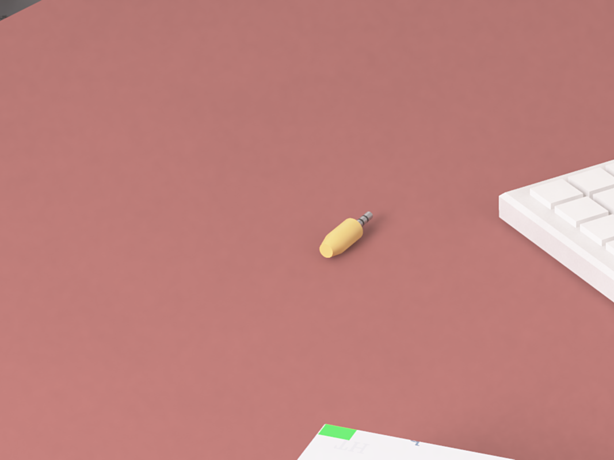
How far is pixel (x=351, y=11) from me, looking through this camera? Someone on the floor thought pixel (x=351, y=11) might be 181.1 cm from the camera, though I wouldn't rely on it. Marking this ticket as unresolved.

The camera depth at pixel (x=351, y=11) is 141.4 cm.

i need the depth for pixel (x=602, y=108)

Seen from the camera, pixel (x=602, y=108) lies at a depth of 130.5 cm.

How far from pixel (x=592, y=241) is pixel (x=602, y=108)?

The Euclidean distance from pixel (x=602, y=108) to pixel (x=592, y=241) measures 15.2 cm.

